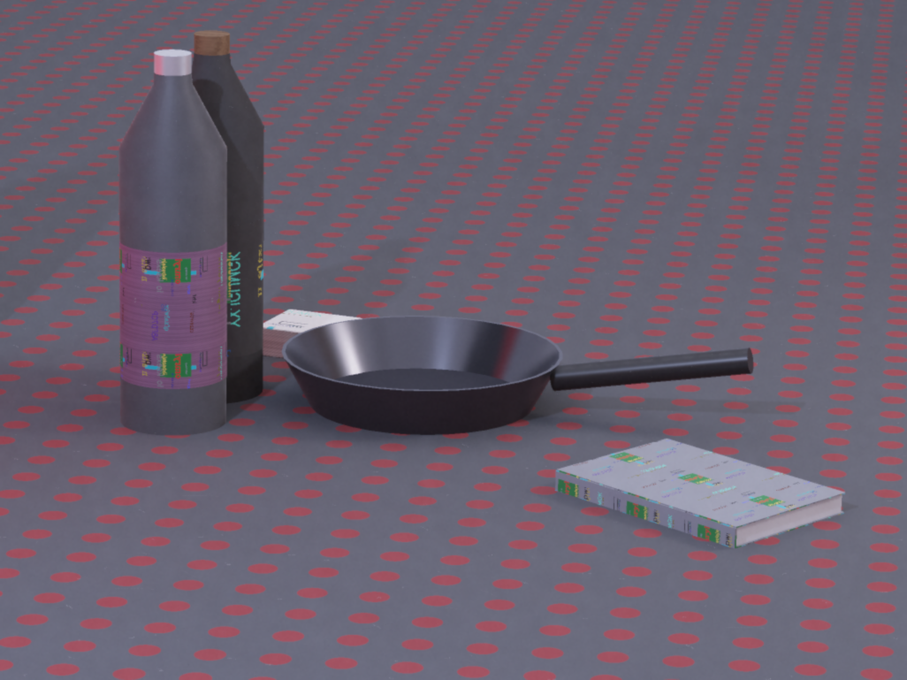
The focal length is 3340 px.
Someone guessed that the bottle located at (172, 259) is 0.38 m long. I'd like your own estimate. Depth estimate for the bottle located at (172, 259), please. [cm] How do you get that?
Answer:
True size ≈ 31.7 cm
Opposite edges: (172, 49), (172, 435)
Apparent size = 435 − 49 = 386 px
Depth = focal length × true size / apparent size = 3340 × 31.7 / 386 = 274.3 cm
